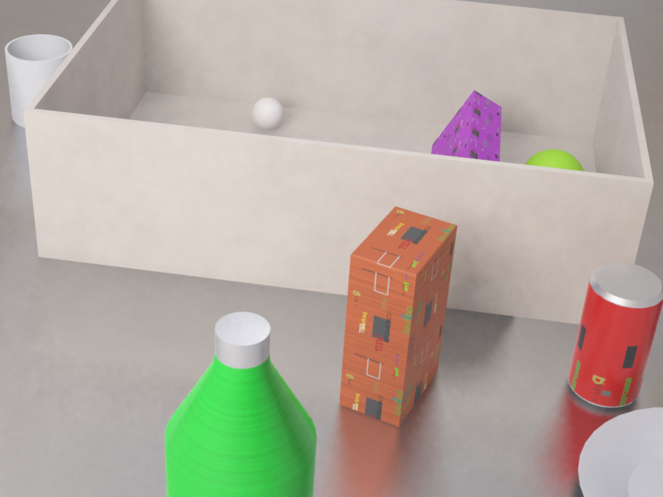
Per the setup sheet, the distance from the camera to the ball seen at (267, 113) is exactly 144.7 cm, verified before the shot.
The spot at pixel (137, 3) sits 145 cm from the camera.
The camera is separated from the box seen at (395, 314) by 97 cm.
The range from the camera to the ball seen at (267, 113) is 144.7 cm.
